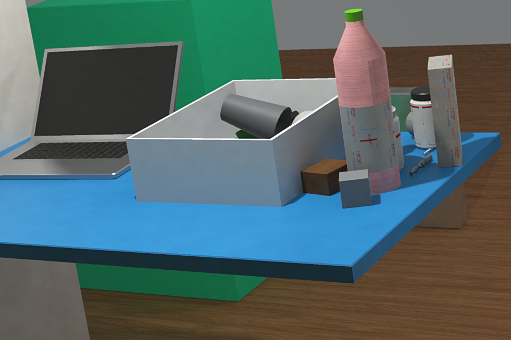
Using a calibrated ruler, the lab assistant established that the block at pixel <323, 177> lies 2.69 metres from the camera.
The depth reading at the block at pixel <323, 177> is 2.69 metres.
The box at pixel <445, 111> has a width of 0.05 metres.
